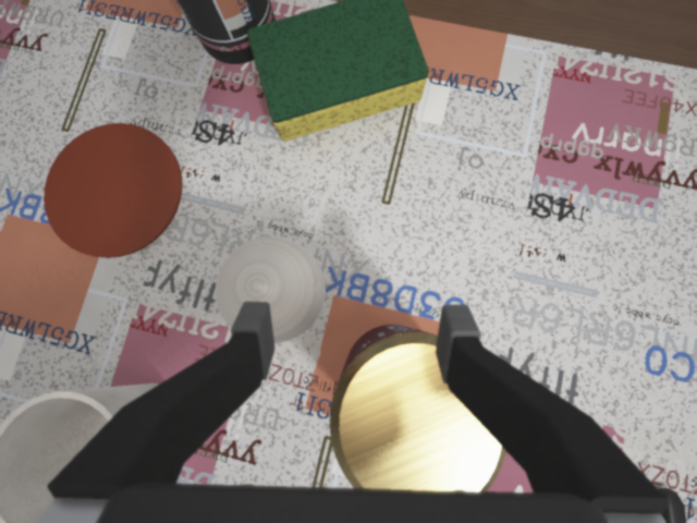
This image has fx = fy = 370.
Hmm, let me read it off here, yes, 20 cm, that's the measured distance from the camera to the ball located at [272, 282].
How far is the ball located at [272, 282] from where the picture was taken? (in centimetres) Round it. 20 cm
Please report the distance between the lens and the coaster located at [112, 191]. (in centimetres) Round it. Around 28 cm
